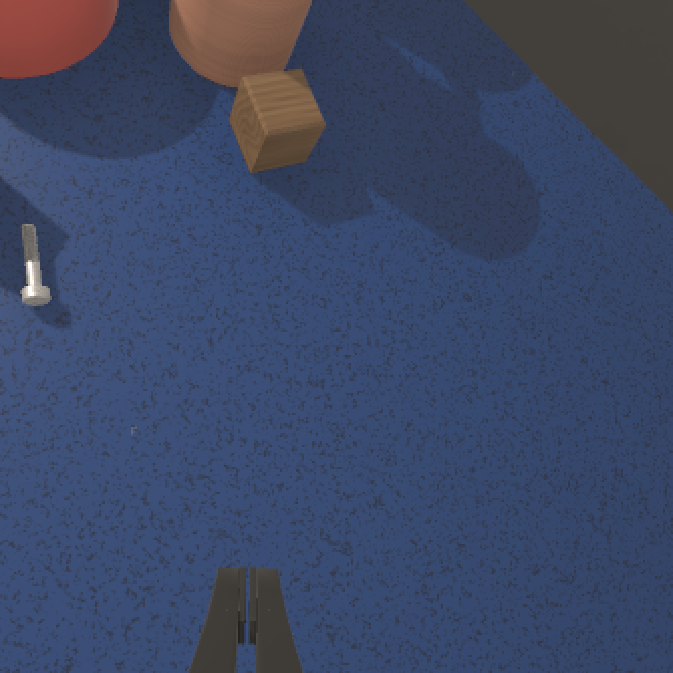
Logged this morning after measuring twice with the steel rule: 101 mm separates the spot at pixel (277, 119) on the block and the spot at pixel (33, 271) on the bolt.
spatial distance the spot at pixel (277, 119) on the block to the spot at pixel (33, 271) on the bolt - 101 mm
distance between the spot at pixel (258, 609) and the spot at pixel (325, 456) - 107 mm
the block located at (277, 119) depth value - 184 mm
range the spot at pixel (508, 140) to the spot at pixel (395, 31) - 75 mm
